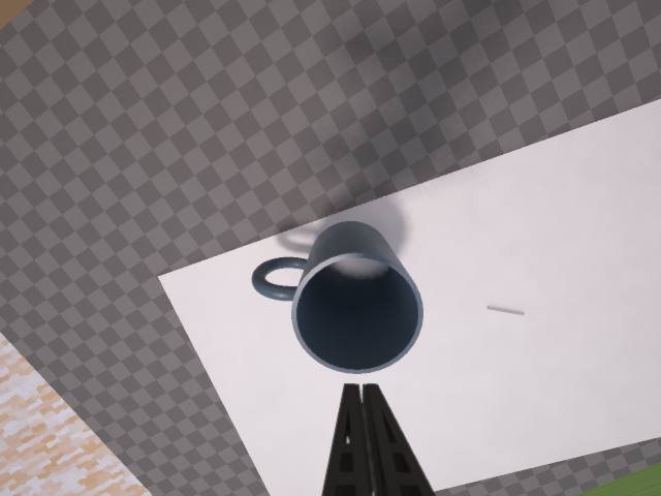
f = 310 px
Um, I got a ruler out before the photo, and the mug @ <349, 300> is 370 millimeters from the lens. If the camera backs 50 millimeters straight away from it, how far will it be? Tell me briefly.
That comes to 420 millimeters.
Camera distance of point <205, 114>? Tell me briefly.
337 millimeters.
